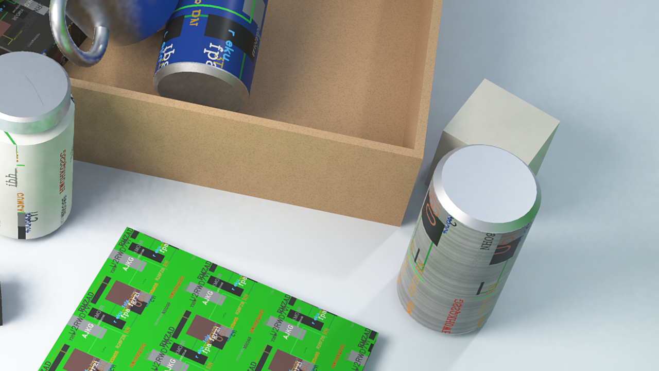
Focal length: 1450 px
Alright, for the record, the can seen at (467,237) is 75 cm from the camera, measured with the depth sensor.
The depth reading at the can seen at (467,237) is 75 cm.
